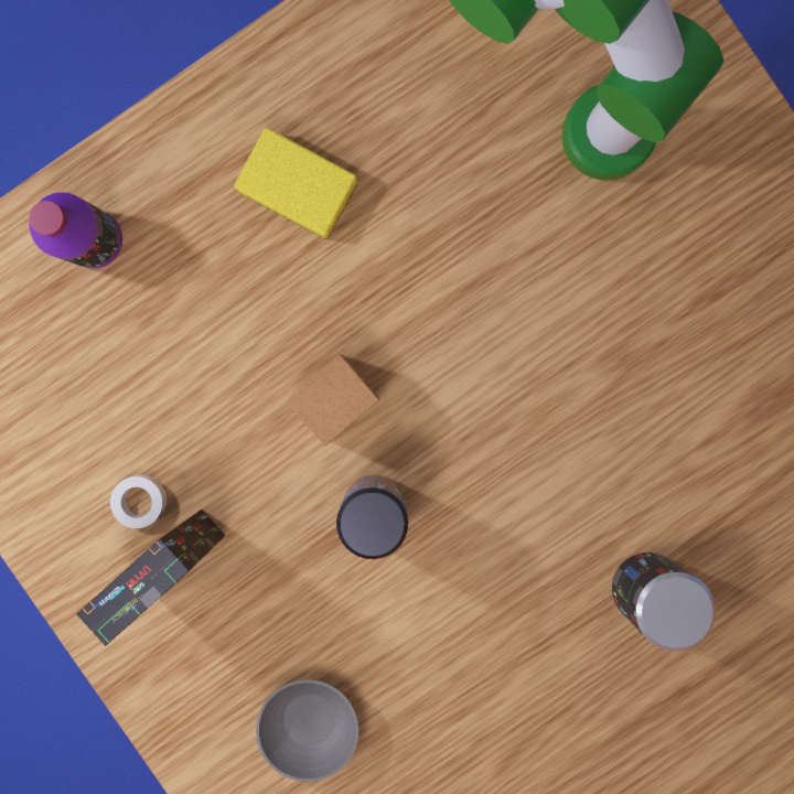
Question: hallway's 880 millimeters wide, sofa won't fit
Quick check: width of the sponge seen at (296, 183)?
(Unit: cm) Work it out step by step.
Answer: Distance ≈ 97.6 cm
Edge pixels: (279, 214), (313, 152)
Apparent span = √((313 − 279)² + (214 − 152)²) = 71 px
Focal length ≈ 980 px
Actual span = distance × apparent span ÷ focal length = 97.6 × 71 ÷ 980 = 7.1 cm
